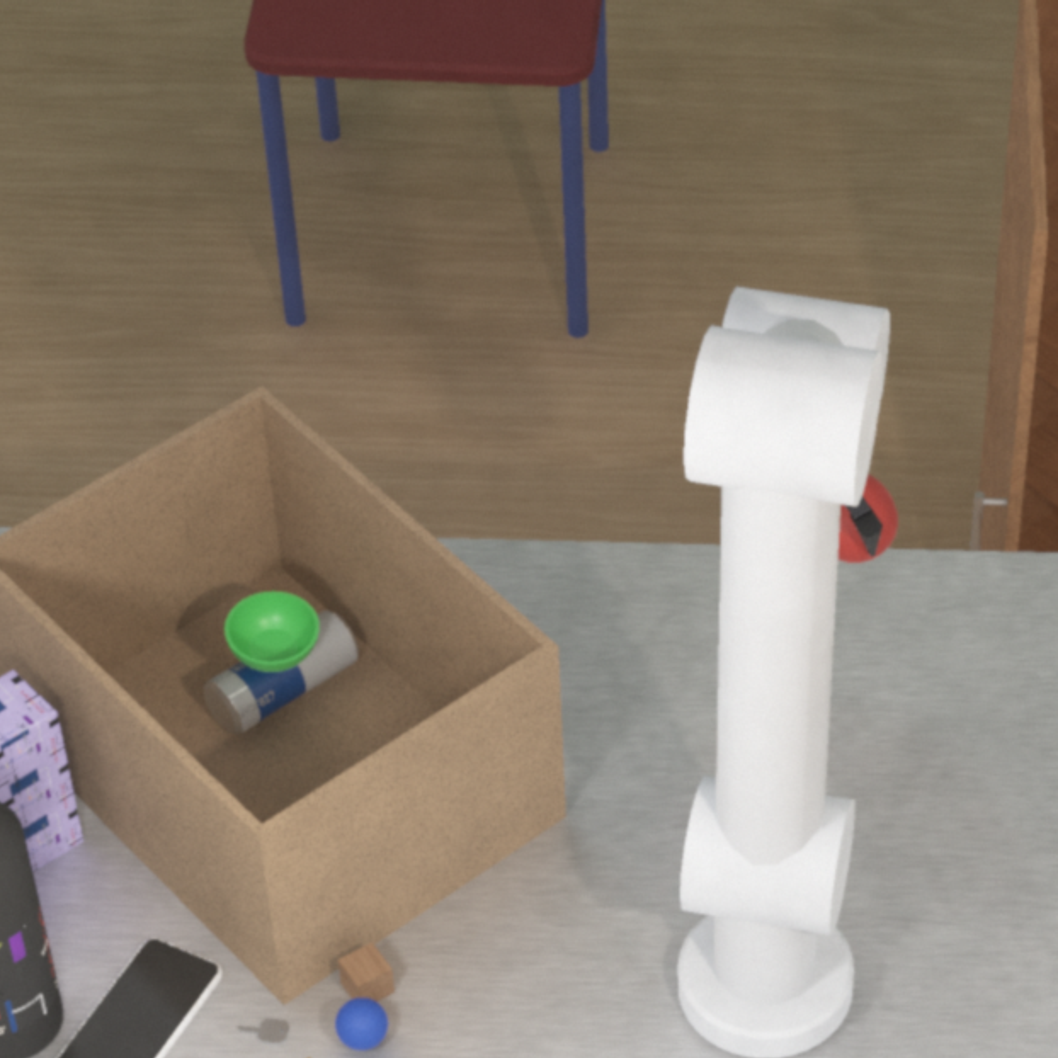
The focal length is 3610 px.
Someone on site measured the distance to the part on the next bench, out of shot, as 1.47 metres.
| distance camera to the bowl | 3.14 metres |
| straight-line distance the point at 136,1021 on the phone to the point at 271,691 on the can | 0.34 metres |
